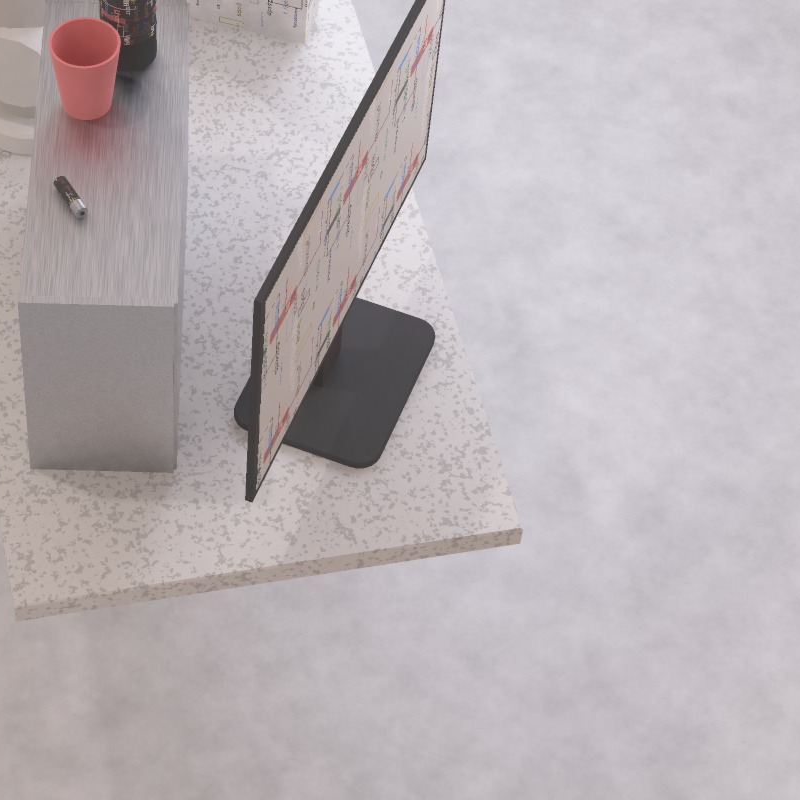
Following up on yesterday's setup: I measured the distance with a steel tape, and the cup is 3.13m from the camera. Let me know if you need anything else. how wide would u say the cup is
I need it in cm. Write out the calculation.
Depth ≈ 313.0 cm (as stated)
Edges: (55, 75), (117, 60)
Size in the image = √((117 - 55)² + (75 - 60)²) = 64 px
Focal length ≈ 2480 px
Real size = depth × size in the image / focal length = 313.0 × 64 / 2480 = 8.1 cm
